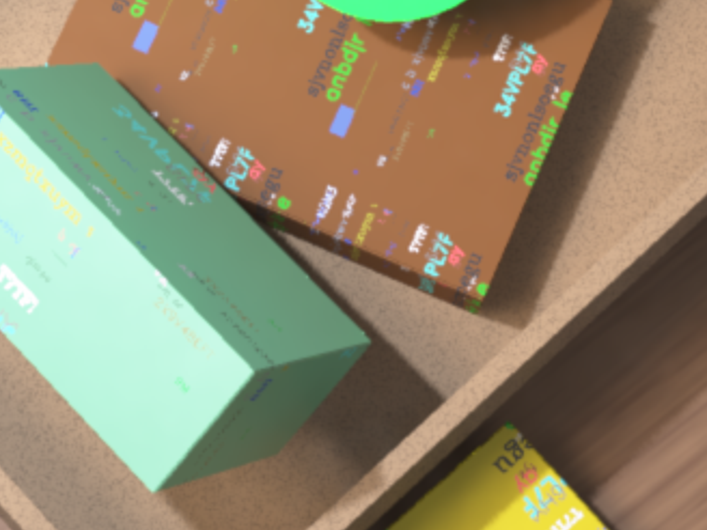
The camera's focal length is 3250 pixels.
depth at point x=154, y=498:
1.3 metres
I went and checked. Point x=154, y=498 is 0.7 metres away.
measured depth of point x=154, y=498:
0.7 metres
